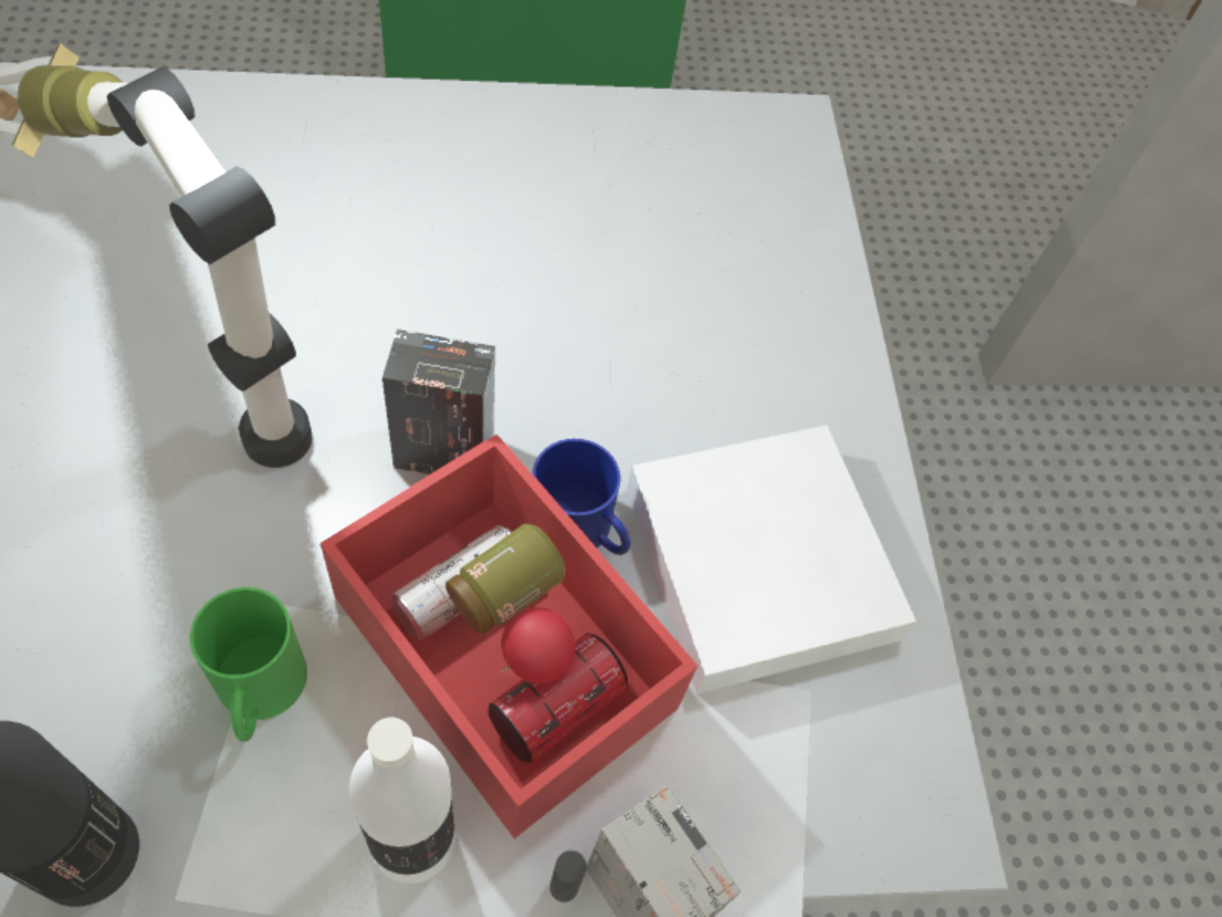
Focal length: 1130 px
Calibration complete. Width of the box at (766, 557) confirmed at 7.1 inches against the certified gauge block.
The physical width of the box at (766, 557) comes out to 7.1 inches.
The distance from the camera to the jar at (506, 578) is 30.6 inches.
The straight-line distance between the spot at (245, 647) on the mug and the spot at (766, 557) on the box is 15.9 inches.
